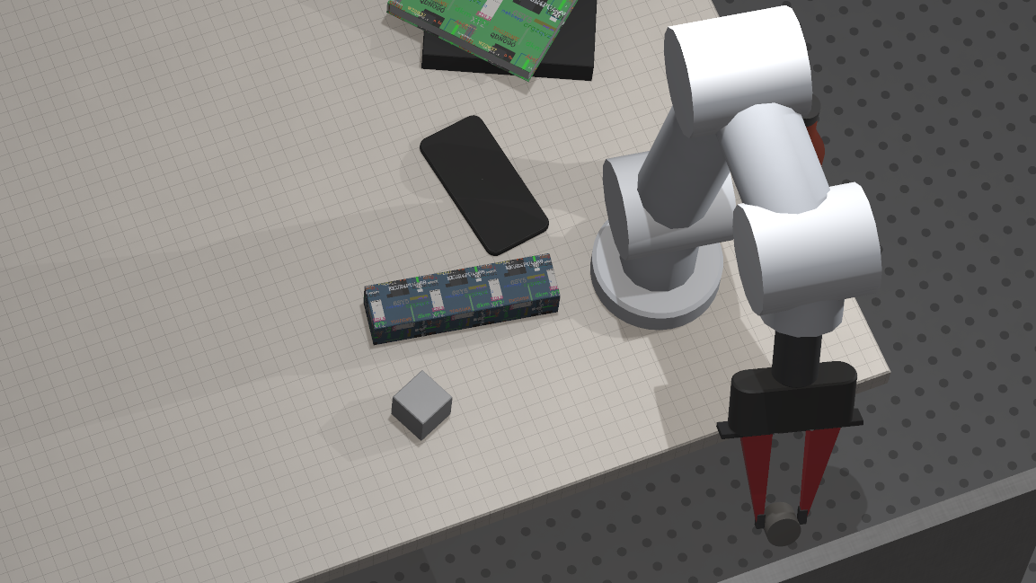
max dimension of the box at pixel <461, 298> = 0.19 m
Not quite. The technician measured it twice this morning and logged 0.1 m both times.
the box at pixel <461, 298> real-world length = 0.1 m
